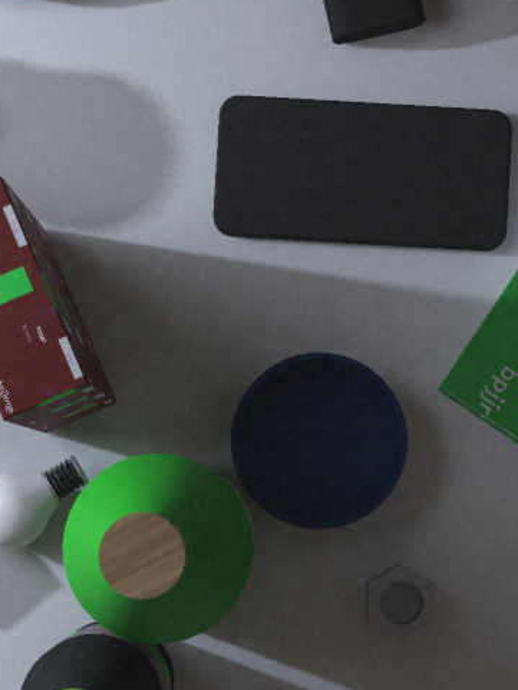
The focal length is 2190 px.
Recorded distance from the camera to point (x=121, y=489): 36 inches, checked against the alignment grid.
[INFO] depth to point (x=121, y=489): 36 inches.
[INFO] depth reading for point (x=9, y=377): 37.7 inches.
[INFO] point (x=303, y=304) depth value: 45.3 inches.
